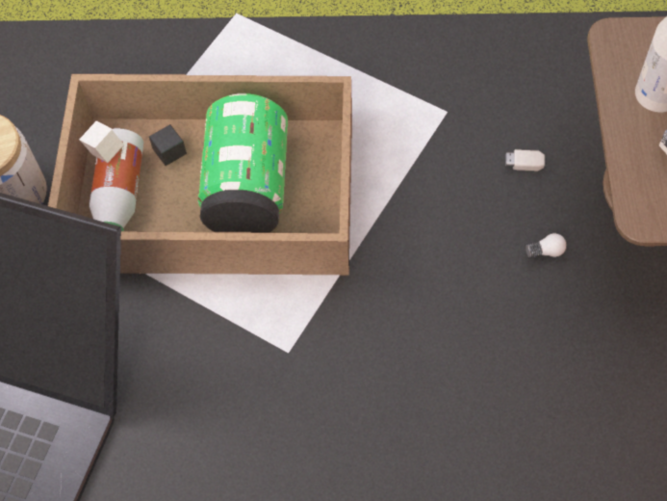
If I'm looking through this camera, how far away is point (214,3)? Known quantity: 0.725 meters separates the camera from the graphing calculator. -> 2.274 meters
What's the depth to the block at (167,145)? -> 1.177 meters
